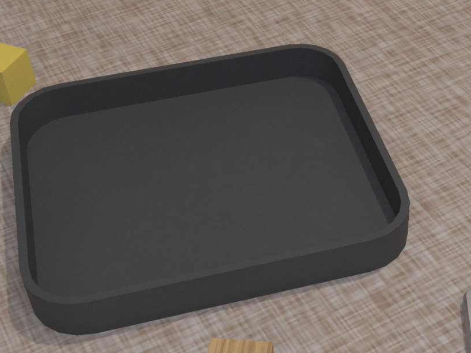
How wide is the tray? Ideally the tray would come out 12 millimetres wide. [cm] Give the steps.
Distance ≈ 73.5 cm
Edge pixels: (16, 222), (382, 140)
Span in pixels = sqrt((382 - 16)^2 + (222 - 140)^2) = 375 px
Focal length ≈ 940 px
True span = distance * span in pixels / focal length = 73.5 * 375 / 940 = 29.3 cm
